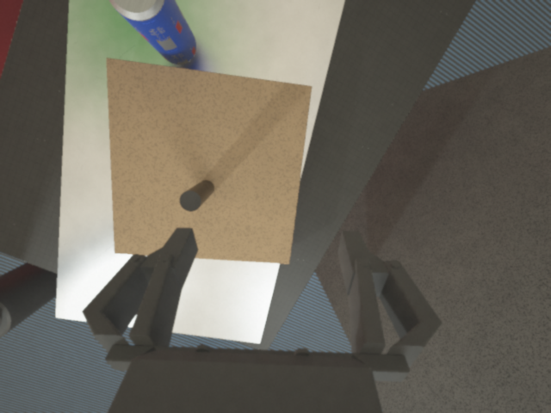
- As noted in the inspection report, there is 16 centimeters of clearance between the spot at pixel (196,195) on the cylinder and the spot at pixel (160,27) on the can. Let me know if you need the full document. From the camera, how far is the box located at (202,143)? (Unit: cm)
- 30.4 centimetres
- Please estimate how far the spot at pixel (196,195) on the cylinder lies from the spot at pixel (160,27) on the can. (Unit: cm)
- 16 centimetres
